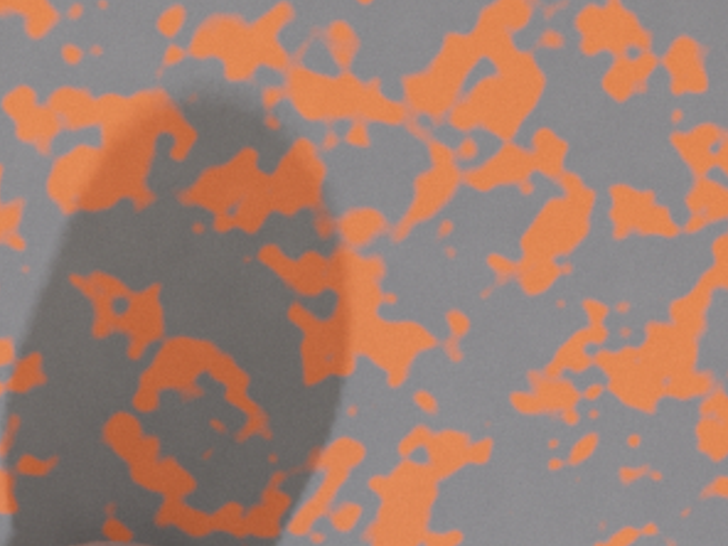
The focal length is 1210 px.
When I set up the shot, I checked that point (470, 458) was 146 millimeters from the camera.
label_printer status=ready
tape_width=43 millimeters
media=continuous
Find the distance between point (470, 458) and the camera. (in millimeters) 146 millimeters.
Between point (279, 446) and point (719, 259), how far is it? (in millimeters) 56 millimeters.
